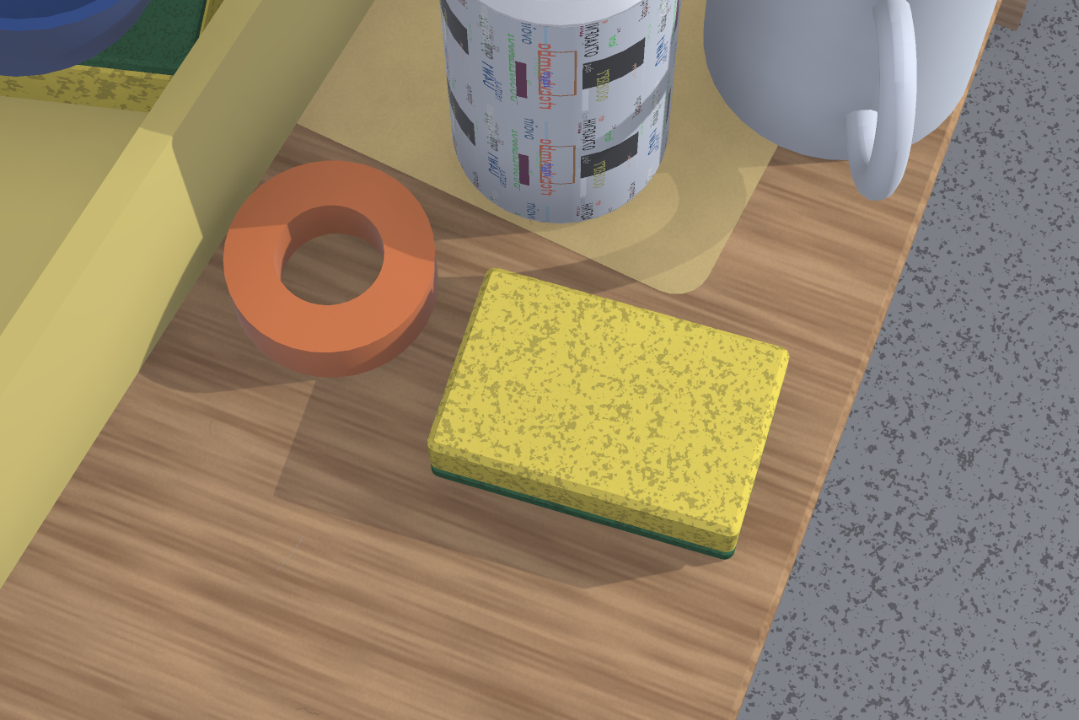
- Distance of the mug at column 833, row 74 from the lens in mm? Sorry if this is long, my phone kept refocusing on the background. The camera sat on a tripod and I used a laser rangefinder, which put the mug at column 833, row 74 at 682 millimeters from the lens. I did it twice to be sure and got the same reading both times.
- 682 mm
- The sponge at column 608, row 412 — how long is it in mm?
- 98 mm
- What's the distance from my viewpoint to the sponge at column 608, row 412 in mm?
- 670 mm
